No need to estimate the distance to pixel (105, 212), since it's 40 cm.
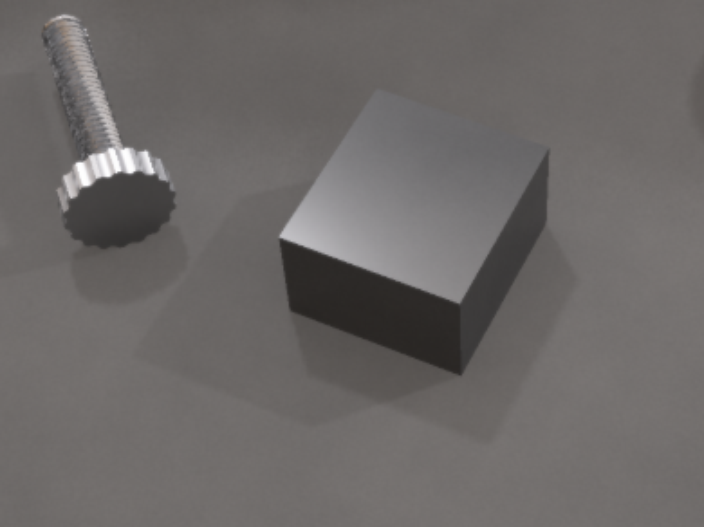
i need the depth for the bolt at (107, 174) about 39.2 cm
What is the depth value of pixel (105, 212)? 40 cm
